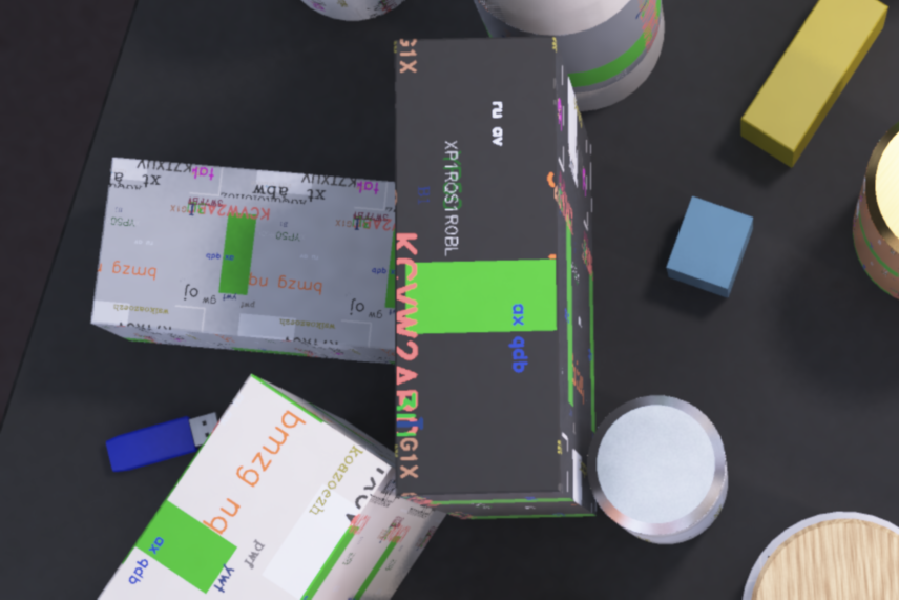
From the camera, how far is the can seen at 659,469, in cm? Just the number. 97
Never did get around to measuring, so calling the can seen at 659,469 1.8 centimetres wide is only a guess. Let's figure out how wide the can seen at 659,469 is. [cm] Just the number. 5.3
